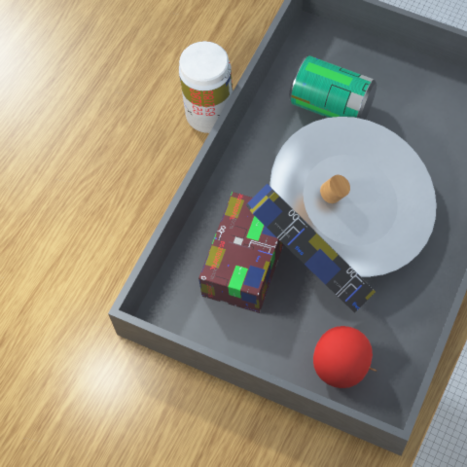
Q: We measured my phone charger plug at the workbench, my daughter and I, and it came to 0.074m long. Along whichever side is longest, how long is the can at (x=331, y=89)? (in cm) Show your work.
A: Depth ≈ 139.7 cm
Edges: (294, 77), (371, 105)
Size in pixels = √((371 − 294)² + (105 − 77)²) = 82 px
Focal length ≈ 980 px
Real size = depth × size in pixels ÷ focal length = 139.7 × 82 ÷ 980 = 11.7 cm
